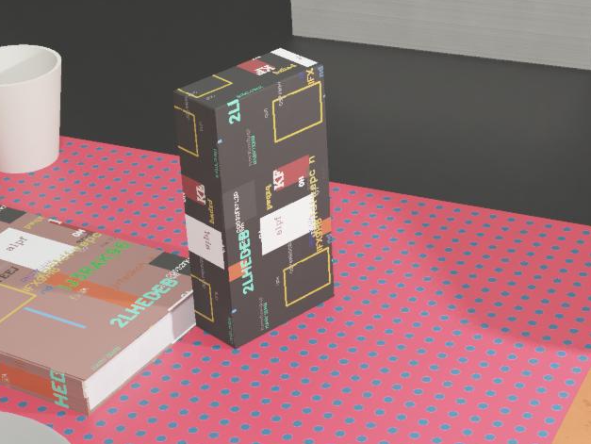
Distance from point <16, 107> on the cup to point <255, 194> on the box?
30.6 centimetres.
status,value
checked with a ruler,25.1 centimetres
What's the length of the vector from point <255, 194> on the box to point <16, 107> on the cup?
25.1 centimetres.
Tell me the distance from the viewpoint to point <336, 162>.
243.4 centimetres.
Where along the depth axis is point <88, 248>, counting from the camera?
89.5 centimetres.
